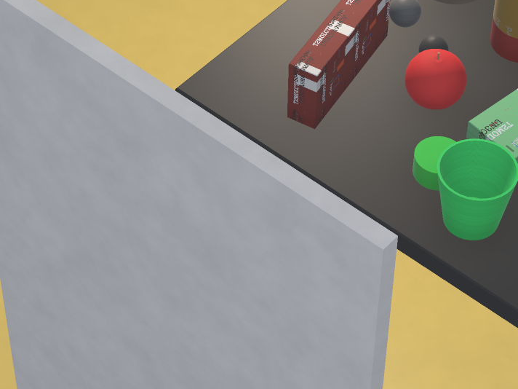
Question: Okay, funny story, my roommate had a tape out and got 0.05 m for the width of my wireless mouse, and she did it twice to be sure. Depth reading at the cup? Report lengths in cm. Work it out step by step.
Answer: Real size ≈ 8.6 cm
Opposite edges: (437, 172), (507, 203)
Apparent size = √((507 − 437)² + (203 − 172)²) = 77 px
Focal length ≈ 1850 px
Distance from the camera = focal length × real size ÷ apparent size = 1850 × 8.6 ÷ 77 = 206.6 cm
